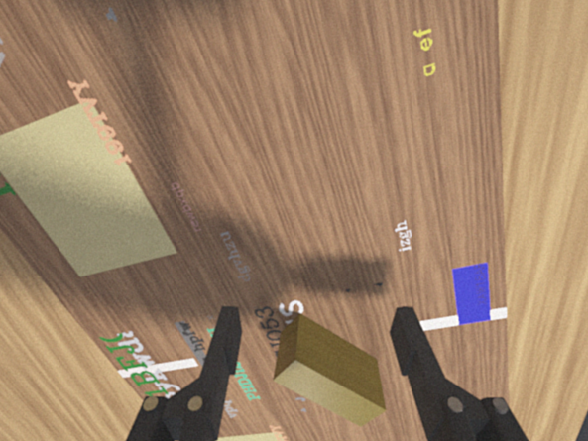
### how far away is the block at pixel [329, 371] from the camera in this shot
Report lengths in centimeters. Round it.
16

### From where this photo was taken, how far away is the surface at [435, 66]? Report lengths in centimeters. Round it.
12

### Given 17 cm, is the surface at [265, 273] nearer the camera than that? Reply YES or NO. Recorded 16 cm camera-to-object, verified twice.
YES

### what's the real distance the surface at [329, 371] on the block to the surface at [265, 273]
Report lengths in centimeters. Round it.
6

